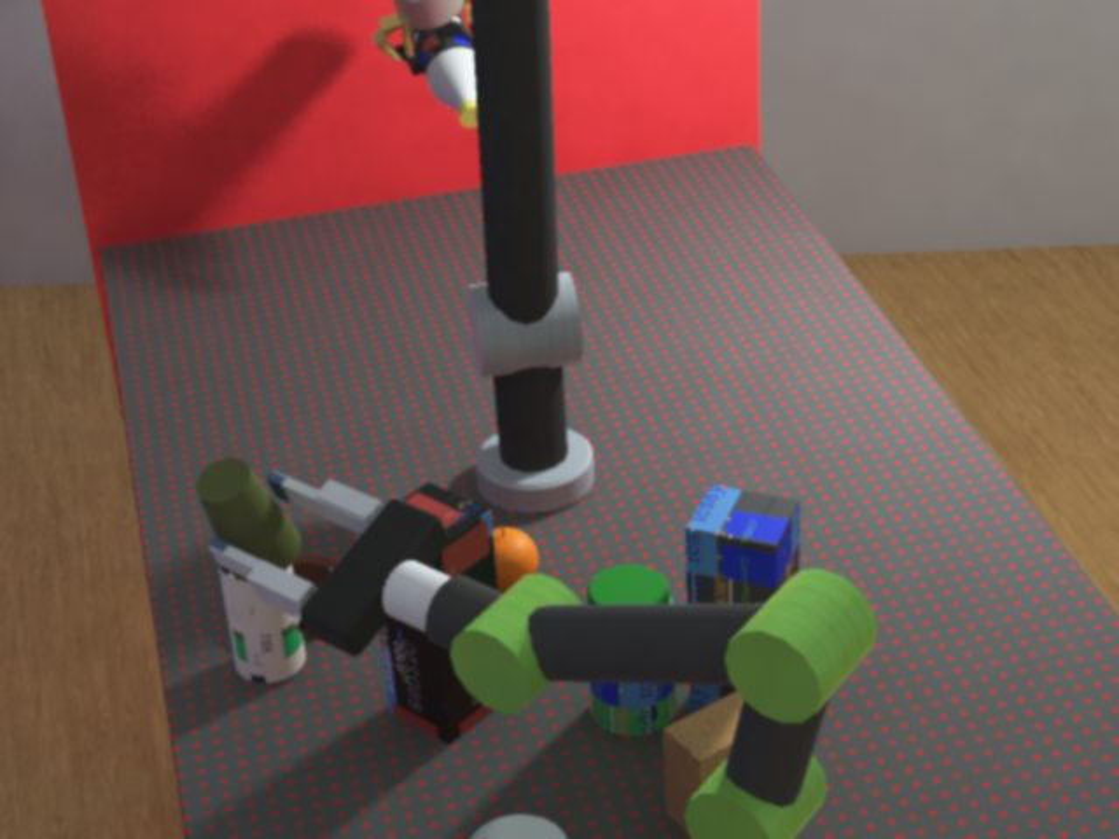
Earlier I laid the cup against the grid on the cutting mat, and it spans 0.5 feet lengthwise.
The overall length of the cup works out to 0.5 feet.
